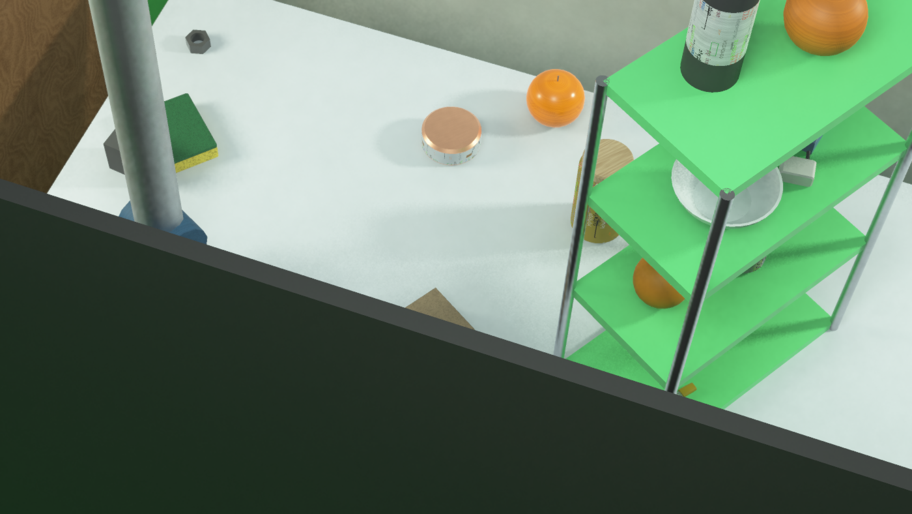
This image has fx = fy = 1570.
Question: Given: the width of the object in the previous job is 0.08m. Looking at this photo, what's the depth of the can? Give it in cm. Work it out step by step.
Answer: Physical size ≈ 8.4 cm
Endpoints: (421, 135), (481, 135)
Size in pixels = 481 - 421 = 60 px
Distance = focal length · physical size / size in pixels = 1570 · 8.4 / 60 = 219.8 cm
